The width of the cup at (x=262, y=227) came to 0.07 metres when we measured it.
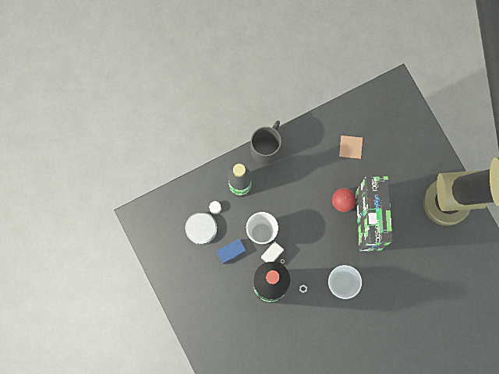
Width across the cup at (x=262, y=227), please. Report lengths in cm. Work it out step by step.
True size ≈ 7.0 cm (given)
There's nothing to calculate: the width is 7.0 cm.
